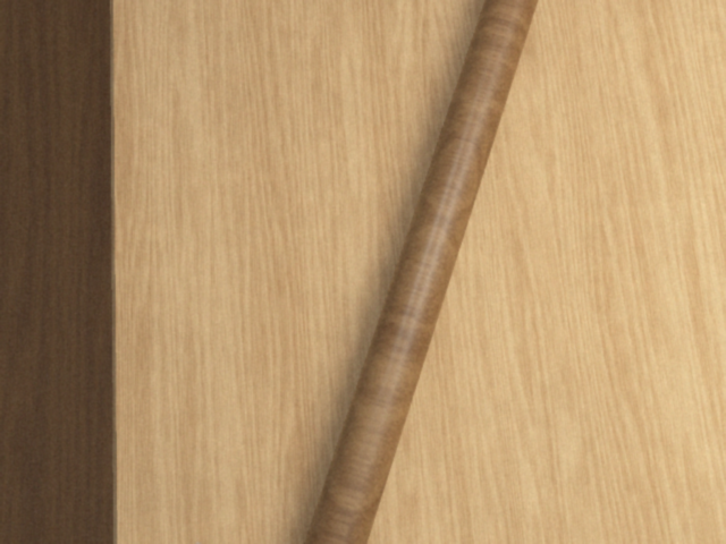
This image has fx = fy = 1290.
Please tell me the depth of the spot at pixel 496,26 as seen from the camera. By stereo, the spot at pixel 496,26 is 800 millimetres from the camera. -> 800 millimetres.
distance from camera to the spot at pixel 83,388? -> 1637 millimetres.
